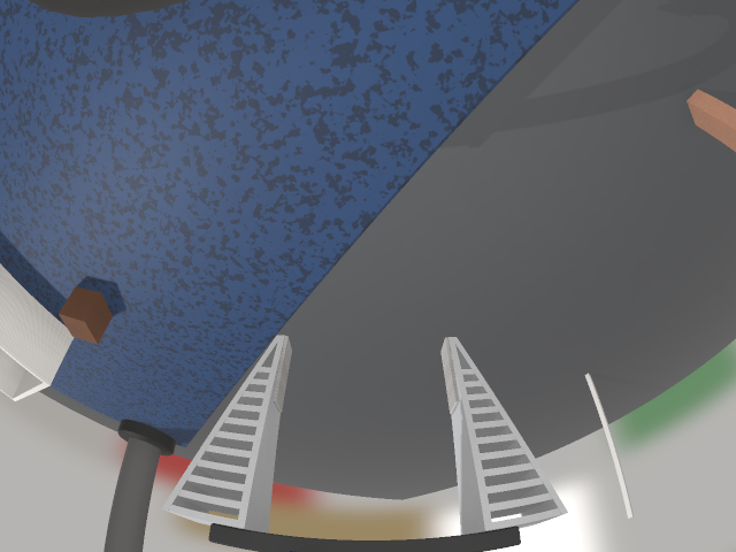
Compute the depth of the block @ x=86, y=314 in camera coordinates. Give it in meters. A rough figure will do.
0.16 m
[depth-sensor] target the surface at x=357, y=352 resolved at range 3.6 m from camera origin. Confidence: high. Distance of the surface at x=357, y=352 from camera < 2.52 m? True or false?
false
